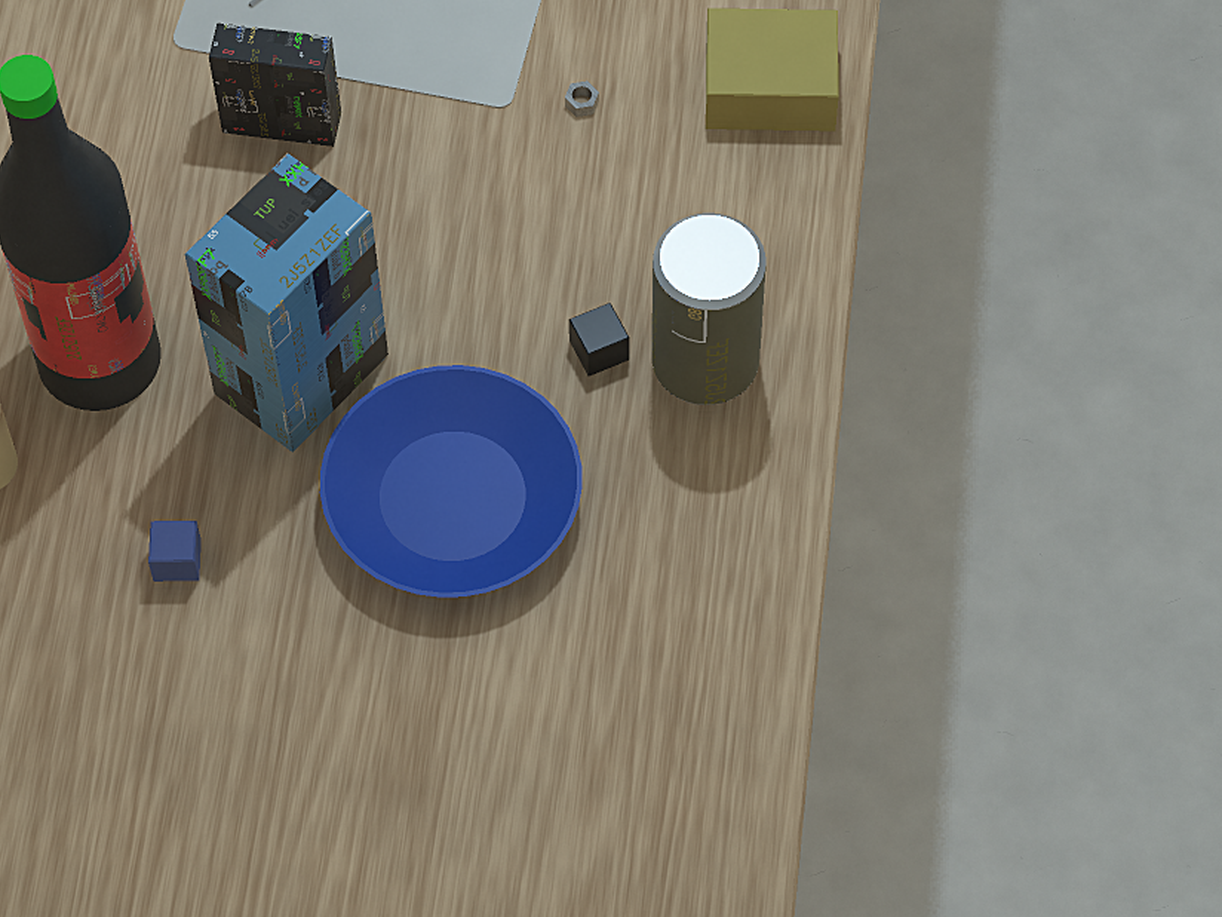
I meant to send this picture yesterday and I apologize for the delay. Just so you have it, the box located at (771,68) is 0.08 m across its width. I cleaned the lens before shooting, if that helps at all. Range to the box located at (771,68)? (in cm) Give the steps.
Physical size = 8.0 cm (from the question)
Endpoints: (706, 68), (837, 68)
Apparent size = 837 - 706 = 131 px
Focal length ≈ 3530 px
Depth = focal length * physical size / apparent size = 3530 * 8.0 / 131 = 215.6 cm
